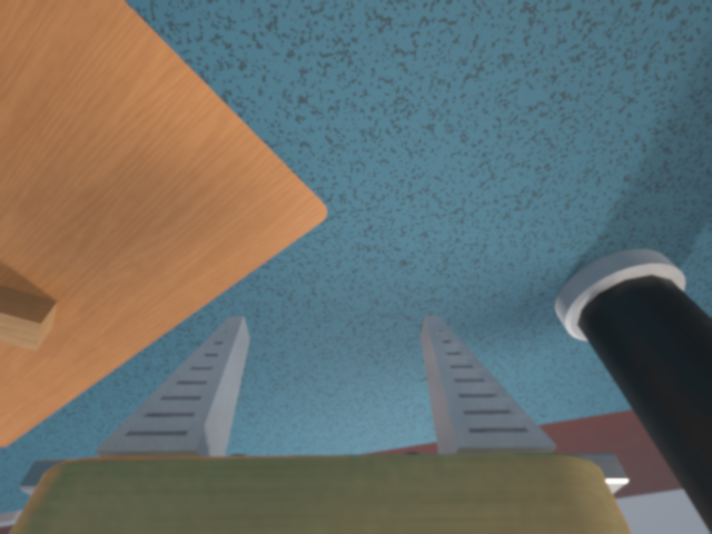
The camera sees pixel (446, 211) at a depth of 25 cm.
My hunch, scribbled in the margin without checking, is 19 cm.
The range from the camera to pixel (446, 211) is 25 cm.
